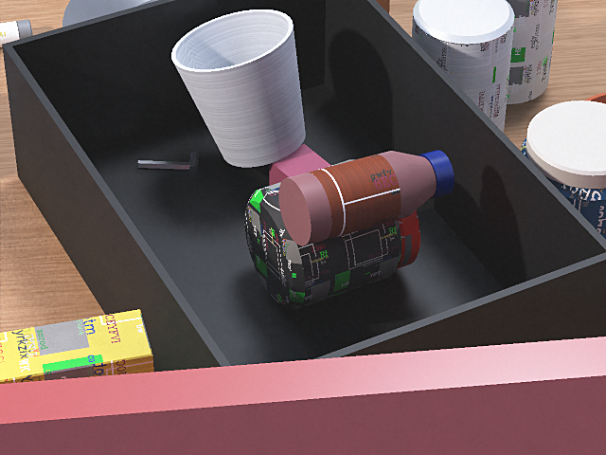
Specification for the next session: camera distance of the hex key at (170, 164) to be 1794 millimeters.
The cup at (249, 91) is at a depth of 1320 millimeters.
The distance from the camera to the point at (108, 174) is 1402 millimeters.
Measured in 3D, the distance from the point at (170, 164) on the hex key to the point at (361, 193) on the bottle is 239 millimeters.
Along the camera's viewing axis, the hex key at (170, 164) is 1403 millimeters out.
